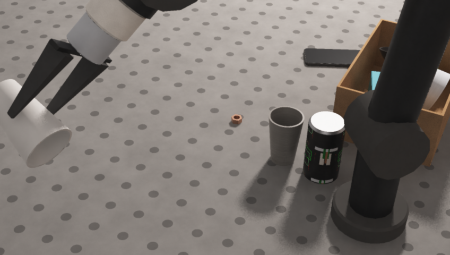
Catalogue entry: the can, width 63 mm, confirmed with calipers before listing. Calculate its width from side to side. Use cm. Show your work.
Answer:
Actual span ≈ 6.3 cm, as given
There's nothing to calculate: the width is 6.3 cm.
